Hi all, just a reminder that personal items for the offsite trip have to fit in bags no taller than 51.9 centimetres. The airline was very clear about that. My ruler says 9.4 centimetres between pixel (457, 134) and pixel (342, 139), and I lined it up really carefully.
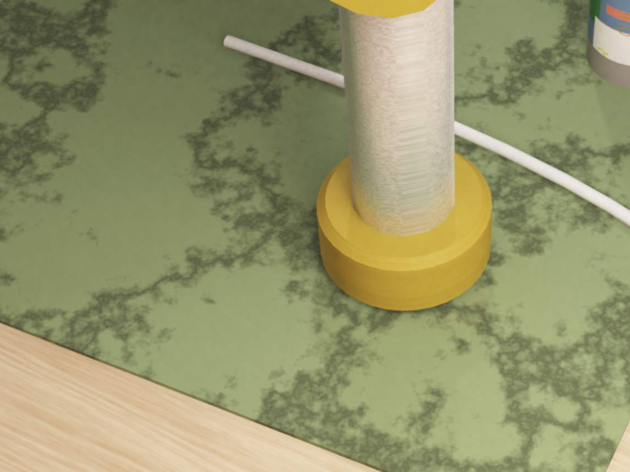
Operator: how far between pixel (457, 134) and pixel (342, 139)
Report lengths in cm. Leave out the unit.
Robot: 9.4
